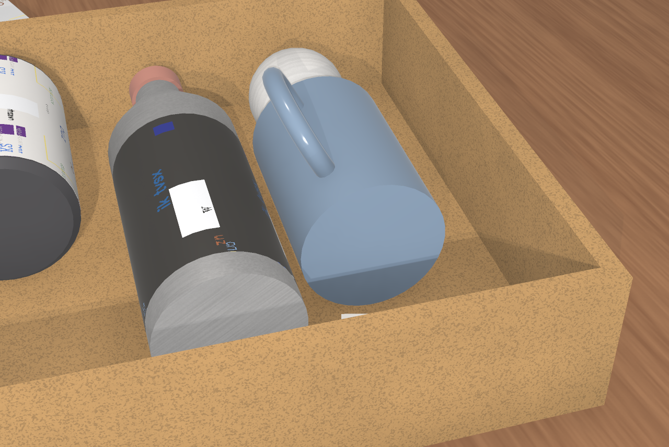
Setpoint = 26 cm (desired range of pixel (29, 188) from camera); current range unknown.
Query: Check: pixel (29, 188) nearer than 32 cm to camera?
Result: No.
